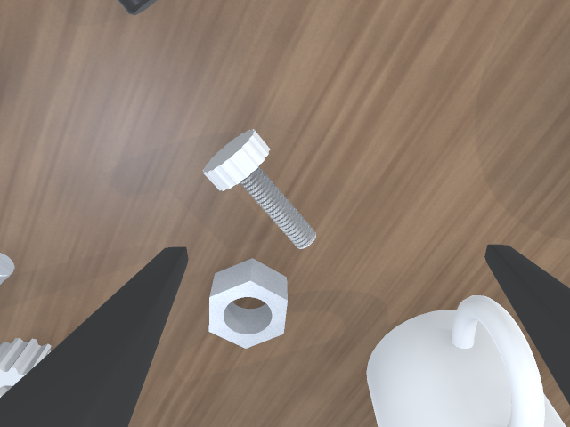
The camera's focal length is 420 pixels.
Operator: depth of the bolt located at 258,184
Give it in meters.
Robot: About 0.155 m
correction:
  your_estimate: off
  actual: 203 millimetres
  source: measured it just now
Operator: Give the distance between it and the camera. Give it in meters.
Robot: 0.203 m
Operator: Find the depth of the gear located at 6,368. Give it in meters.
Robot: About 0.253 m
